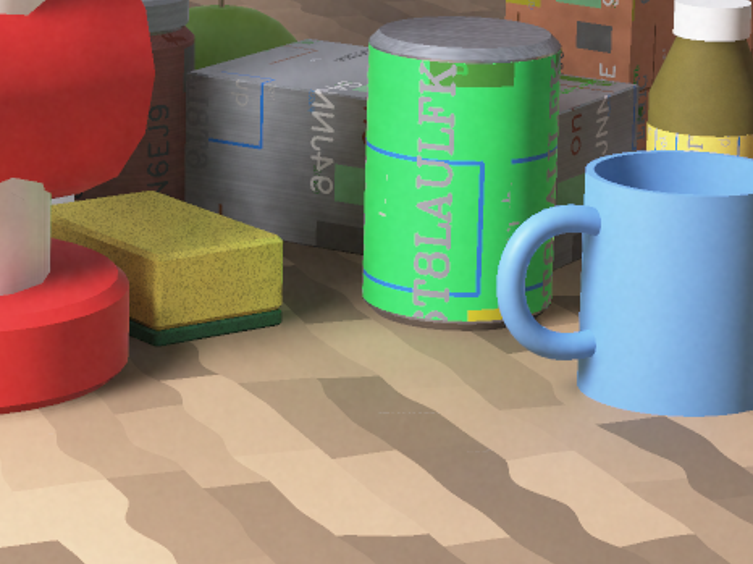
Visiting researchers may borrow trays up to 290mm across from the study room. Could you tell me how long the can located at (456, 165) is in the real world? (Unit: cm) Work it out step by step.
Distance ≈ 128.6 cm
Edge pixels: (457, 330), (465, 17)
Span in the image = √((465 − 457)² + (330 − 17)²) = 313 px
Focal length ≈ 3340 px
True span = distance × span in the image ÷ focal length = 128.6 × 313 ÷ 3340 = 12.1 cm
